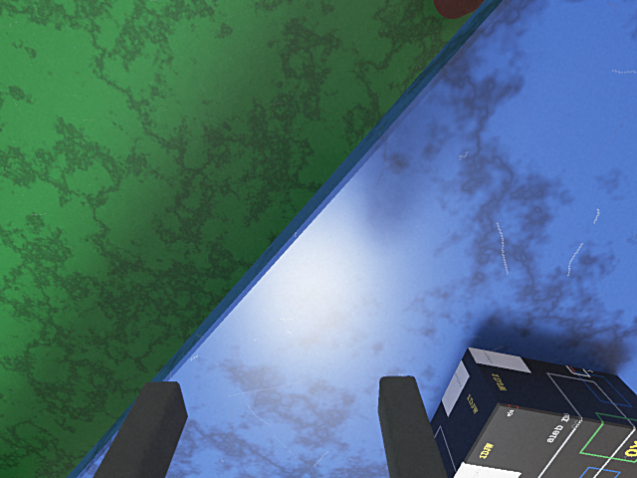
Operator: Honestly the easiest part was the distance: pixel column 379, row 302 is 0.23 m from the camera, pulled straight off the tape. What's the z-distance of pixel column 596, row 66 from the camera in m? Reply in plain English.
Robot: 0.174 m from the camera.
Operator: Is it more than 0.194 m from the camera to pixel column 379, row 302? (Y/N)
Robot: Y
